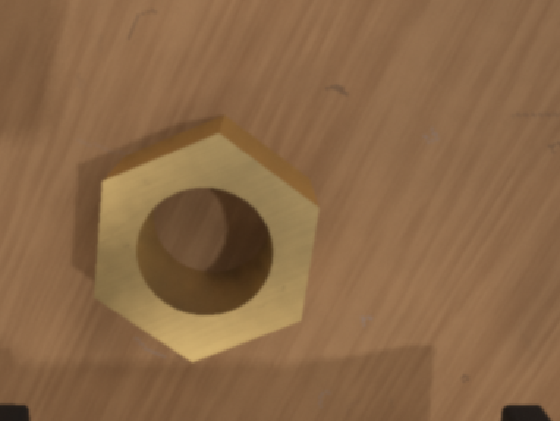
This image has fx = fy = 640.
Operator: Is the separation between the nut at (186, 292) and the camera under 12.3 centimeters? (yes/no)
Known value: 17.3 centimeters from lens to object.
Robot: no
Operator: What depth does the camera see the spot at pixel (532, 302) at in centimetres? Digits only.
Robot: 19.6
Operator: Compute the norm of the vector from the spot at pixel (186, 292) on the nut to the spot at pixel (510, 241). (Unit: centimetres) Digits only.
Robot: 9.5
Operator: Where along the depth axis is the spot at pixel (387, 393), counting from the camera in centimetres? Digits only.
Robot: 20.4
